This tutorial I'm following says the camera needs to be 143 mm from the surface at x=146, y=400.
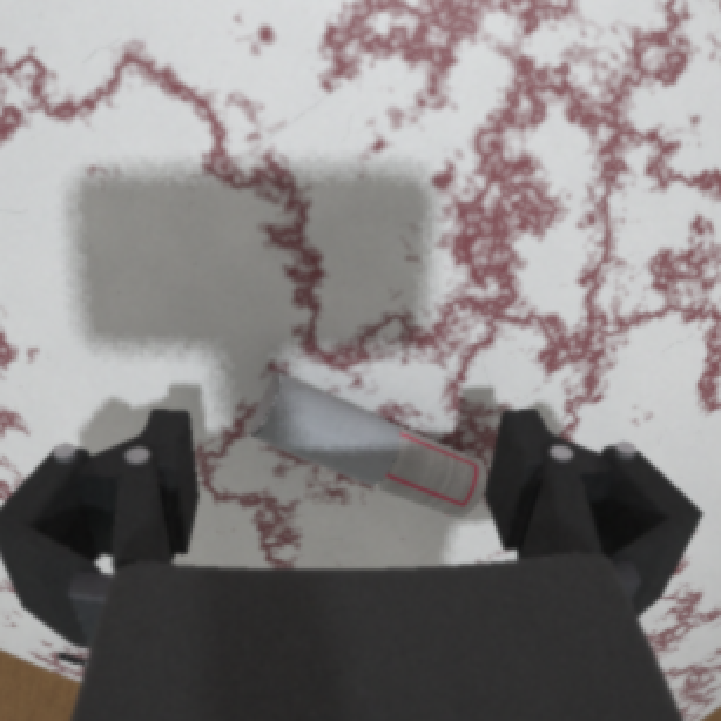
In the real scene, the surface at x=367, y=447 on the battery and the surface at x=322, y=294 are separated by 41 mm, point to point.
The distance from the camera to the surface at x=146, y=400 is 172 mm.
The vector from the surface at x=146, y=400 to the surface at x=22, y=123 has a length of 83 mm.
